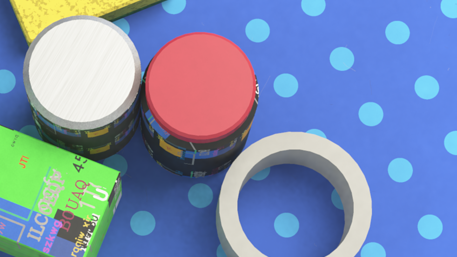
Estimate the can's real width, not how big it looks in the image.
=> ~7.2 cm
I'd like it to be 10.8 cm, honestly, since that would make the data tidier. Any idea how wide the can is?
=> ~7.2 cm
